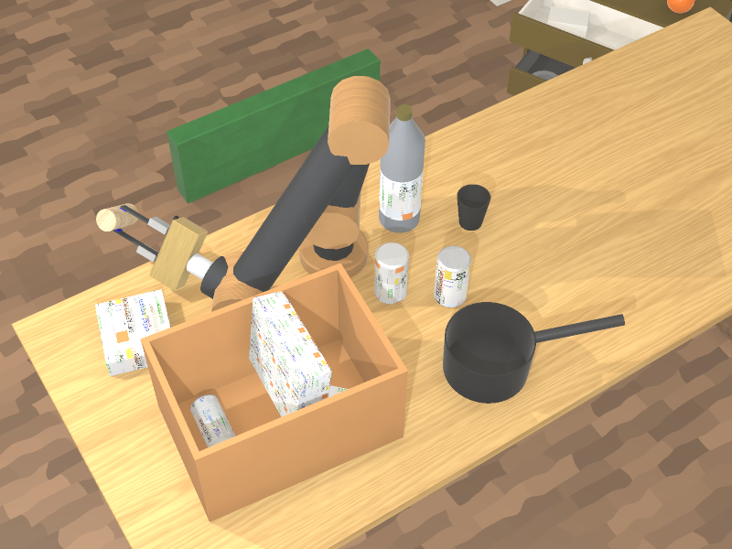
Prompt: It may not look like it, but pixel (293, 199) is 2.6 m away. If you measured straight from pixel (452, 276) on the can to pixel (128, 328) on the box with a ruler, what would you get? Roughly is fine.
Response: ~0.8 m

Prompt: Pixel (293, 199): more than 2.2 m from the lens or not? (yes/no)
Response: yes

